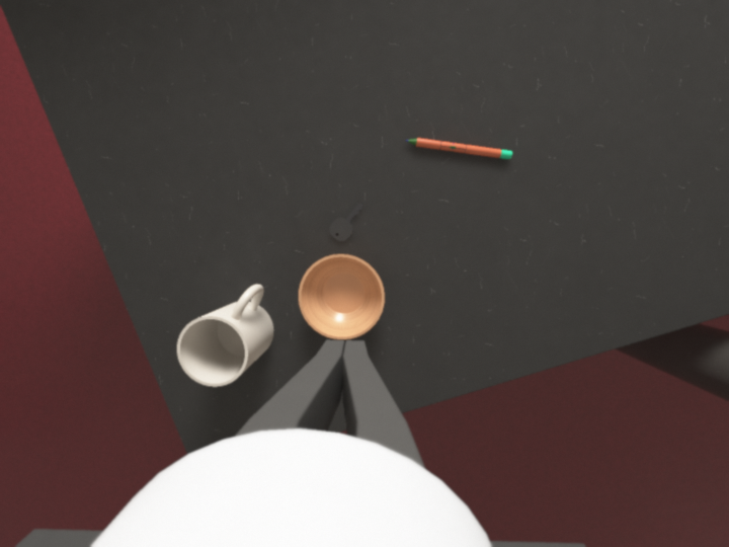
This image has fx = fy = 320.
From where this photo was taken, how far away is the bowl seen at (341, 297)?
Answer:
39.4 centimeters
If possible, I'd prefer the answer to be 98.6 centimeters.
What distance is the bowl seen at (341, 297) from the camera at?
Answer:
39.4 centimeters
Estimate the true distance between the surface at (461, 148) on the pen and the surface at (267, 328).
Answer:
31.3 centimeters
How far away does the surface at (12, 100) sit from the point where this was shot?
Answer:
100.4 centimeters
